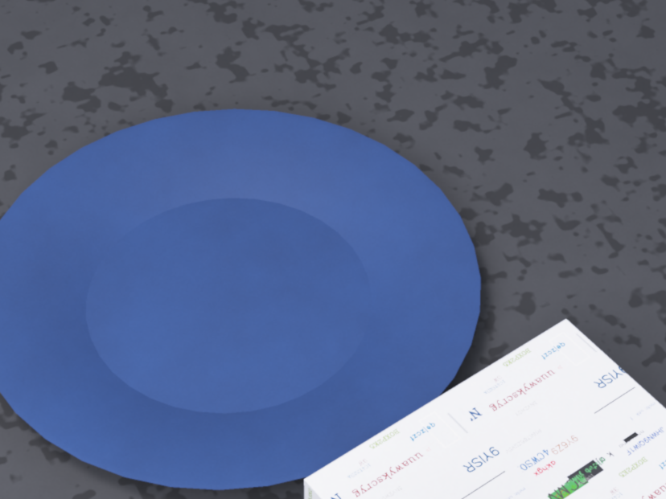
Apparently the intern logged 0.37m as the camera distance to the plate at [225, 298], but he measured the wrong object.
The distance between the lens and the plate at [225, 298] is 0.71m.
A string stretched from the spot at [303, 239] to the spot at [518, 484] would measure 0.17m.
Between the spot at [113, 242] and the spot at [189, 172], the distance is 0.05m.
